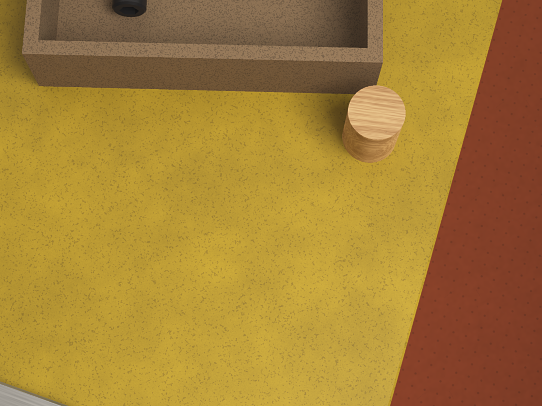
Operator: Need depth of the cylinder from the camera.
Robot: 908 mm.
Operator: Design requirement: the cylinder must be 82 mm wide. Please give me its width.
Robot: 45 mm.
